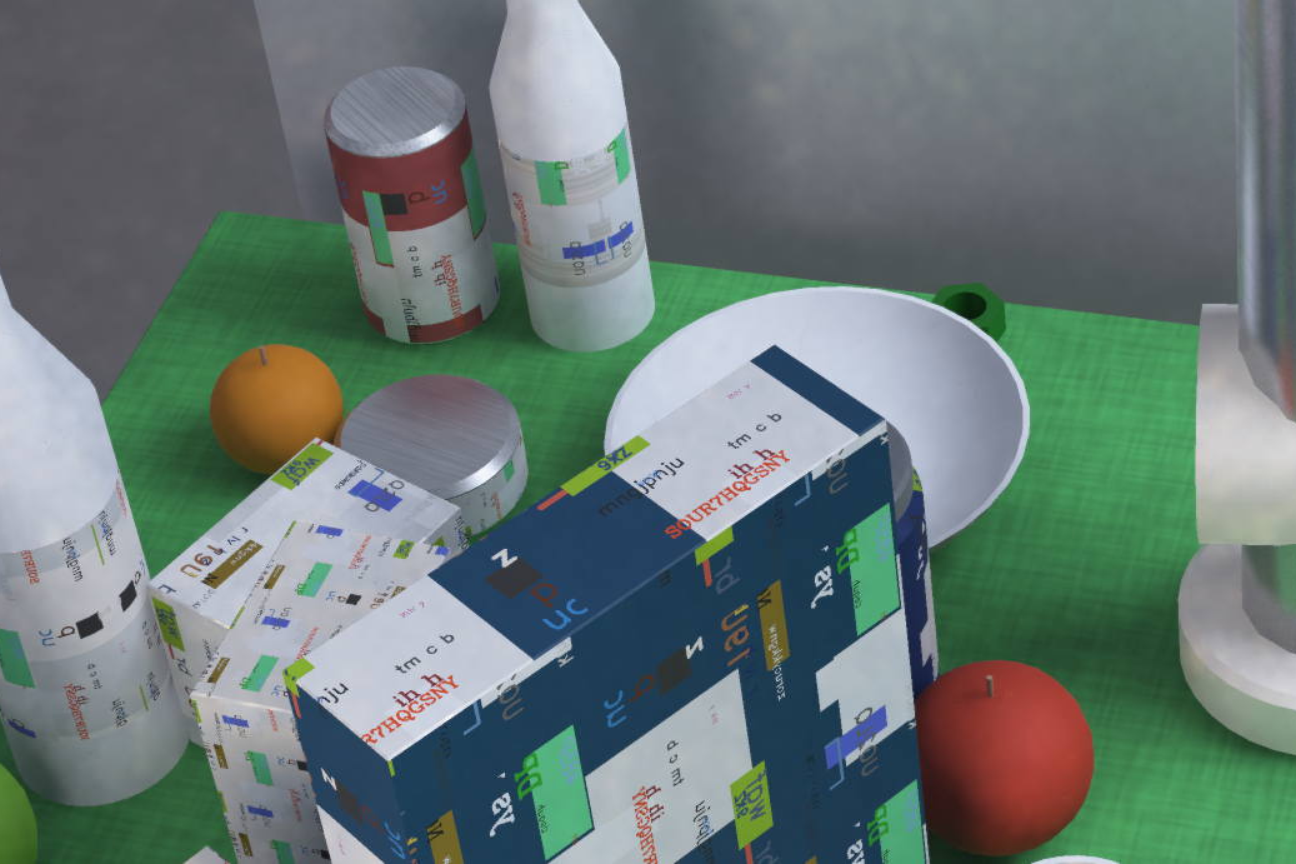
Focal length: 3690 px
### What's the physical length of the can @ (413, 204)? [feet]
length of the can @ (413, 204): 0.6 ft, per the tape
0.6 ft.

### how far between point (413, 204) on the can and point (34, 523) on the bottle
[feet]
It comes to 1.4 ft.

